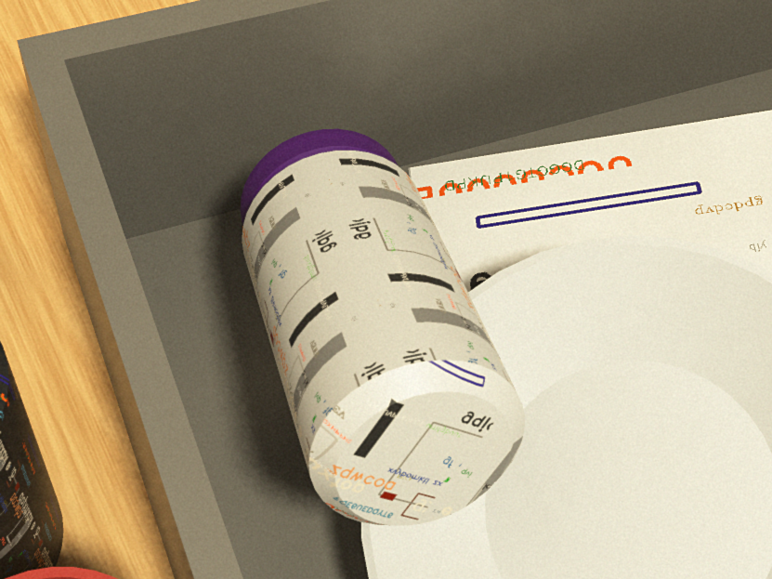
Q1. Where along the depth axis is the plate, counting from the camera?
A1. ~445 millimeters

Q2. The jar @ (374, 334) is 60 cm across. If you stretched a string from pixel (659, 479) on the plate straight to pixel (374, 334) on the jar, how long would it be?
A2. ~123 millimeters

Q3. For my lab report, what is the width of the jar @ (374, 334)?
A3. 60 cm can't be right. It looks like about 60 millimeters.

